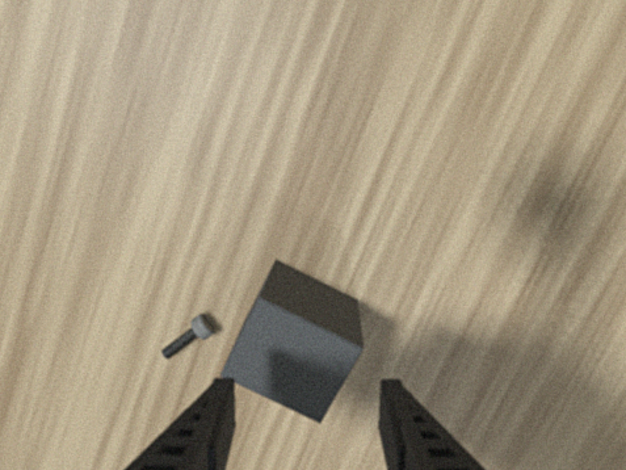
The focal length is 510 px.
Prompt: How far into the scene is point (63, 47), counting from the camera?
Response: 21.7 cm.

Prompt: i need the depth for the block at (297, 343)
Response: 18.7 cm.

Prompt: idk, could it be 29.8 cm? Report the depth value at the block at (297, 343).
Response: 18.7 cm.

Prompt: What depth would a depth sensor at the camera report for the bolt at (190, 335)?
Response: 23.6 cm.

